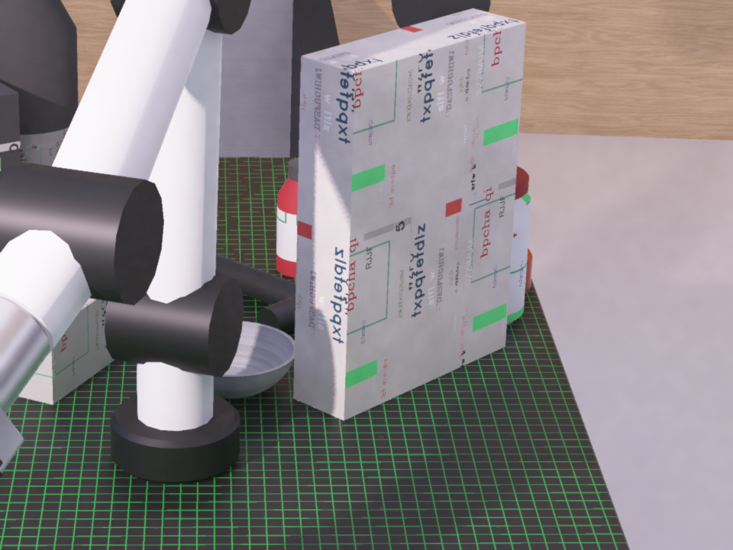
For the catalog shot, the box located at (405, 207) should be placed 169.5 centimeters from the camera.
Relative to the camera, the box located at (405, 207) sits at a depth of 160.1 centimeters.
